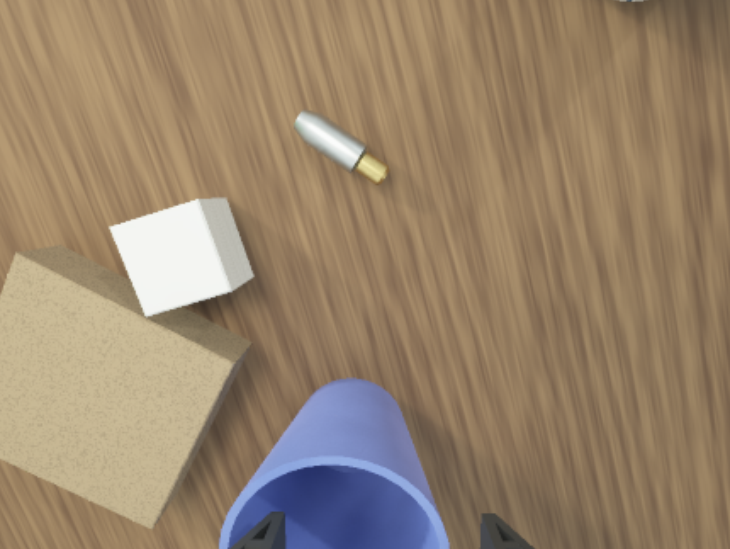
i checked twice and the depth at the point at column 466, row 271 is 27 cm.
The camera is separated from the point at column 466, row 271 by 27 cm.
